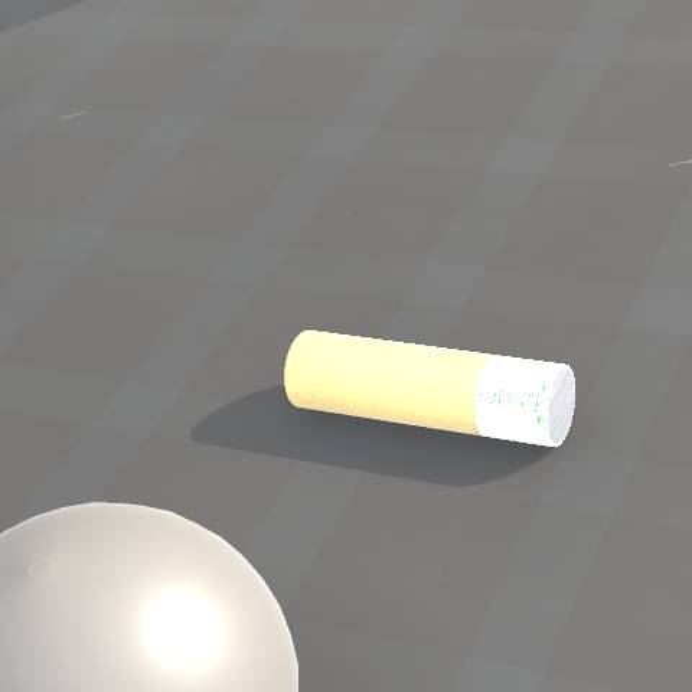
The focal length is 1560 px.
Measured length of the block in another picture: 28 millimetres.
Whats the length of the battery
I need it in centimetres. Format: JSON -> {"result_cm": 6.7}
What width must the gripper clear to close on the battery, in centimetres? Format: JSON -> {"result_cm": 1.7}
